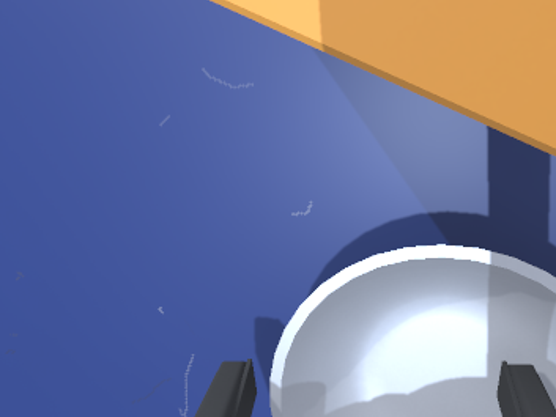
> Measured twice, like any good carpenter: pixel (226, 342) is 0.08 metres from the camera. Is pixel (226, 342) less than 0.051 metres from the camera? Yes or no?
no
